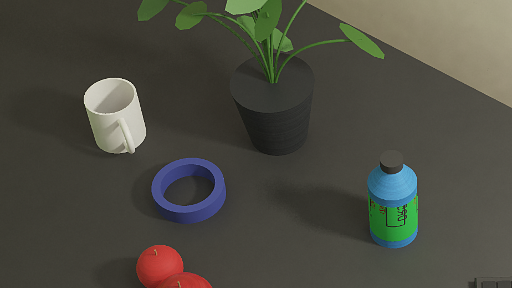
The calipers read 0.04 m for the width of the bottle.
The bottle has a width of 0.04 m.
